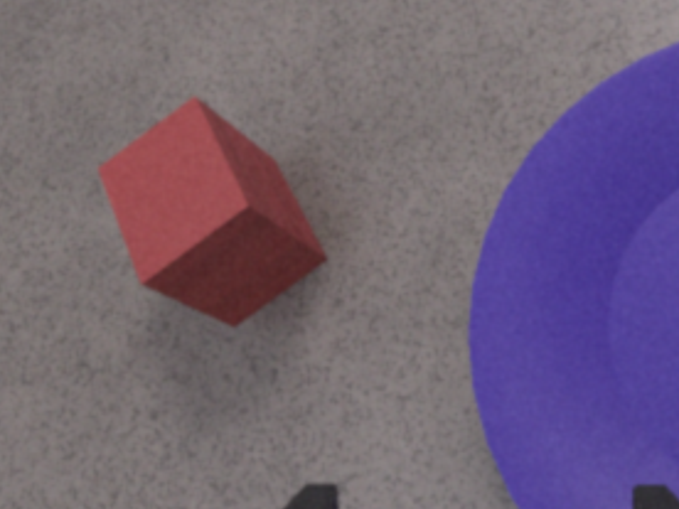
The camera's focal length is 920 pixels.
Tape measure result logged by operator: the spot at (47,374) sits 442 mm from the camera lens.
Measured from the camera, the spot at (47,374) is 442 mm away.
